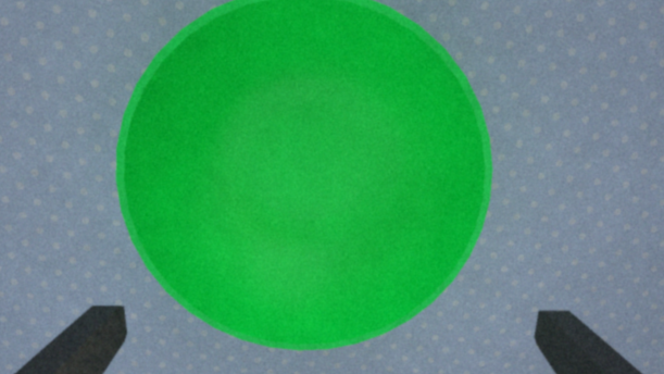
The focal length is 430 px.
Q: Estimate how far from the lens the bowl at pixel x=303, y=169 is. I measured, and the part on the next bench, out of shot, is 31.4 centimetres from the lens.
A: 21.1 centimetres
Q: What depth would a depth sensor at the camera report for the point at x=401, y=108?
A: 19.3 centimetres
